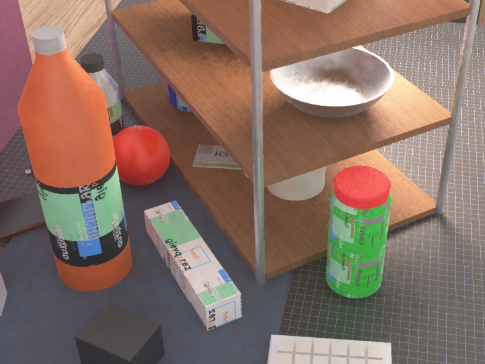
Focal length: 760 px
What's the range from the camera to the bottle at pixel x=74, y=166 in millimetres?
777 mm

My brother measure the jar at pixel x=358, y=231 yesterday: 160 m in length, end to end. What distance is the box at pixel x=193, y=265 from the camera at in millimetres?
866 mm

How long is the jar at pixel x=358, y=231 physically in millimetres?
Roughly 158 mm. The 160 m figure must have the wrong number or unit.

